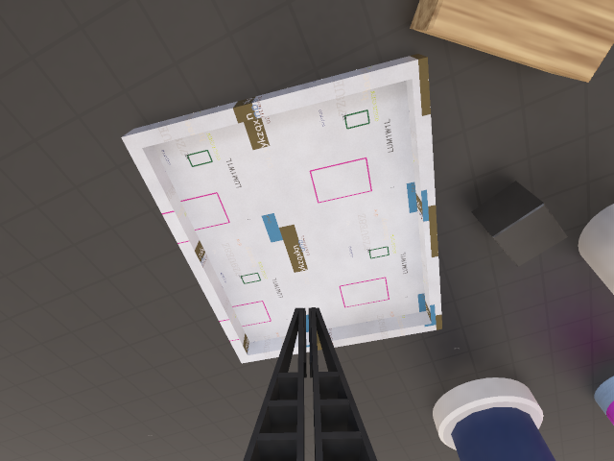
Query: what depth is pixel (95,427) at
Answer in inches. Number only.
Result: 13.2
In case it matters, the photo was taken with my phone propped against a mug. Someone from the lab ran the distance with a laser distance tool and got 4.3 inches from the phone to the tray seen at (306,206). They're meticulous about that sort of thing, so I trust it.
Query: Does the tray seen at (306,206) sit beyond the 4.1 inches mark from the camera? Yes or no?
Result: yes
